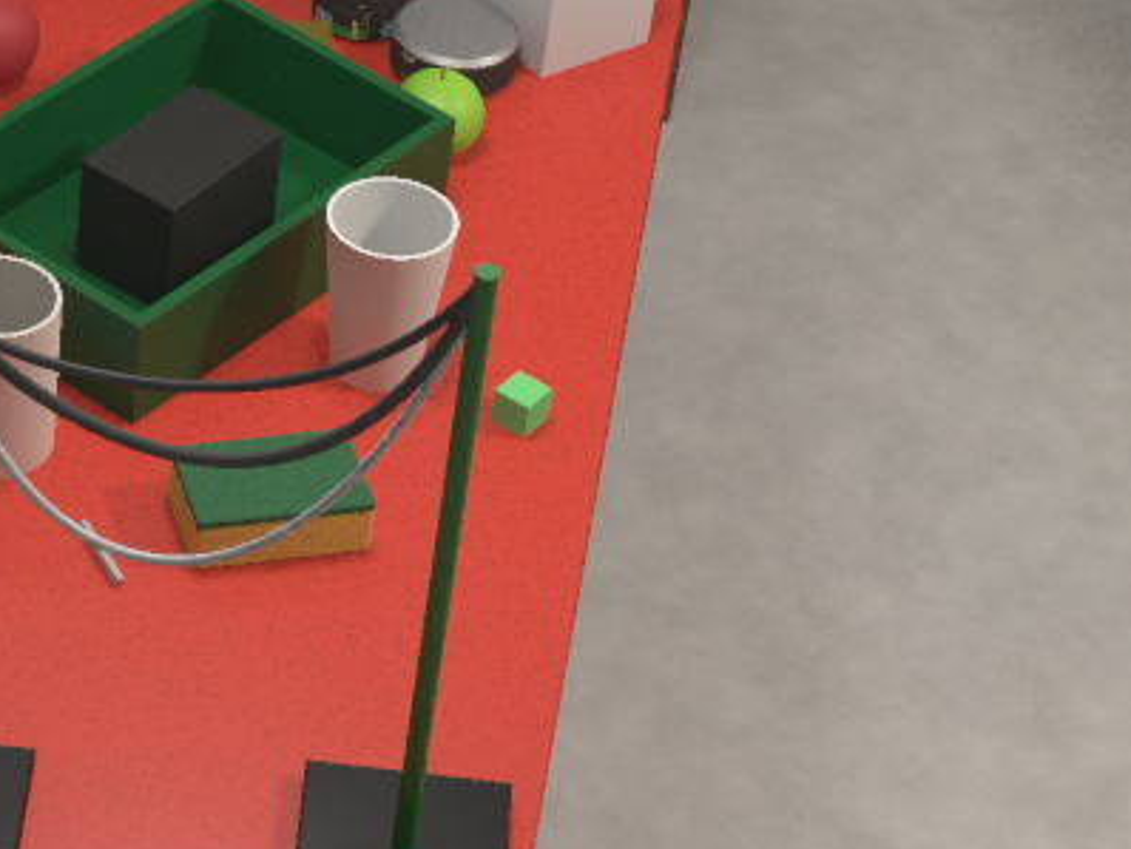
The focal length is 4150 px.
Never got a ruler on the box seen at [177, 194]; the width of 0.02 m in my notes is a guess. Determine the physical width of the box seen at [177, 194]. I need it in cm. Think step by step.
Distance from the camera ~ 256.3 cm
Edges: (130, 127), (220, 258)
Size in the image = sqrt((220 - 130)**2 + (258 - 127)**2) = 159 px
Actual size = distance from the camera * size in the image / focal length = 256.3 * 159 / 4150 = 9.8 cm
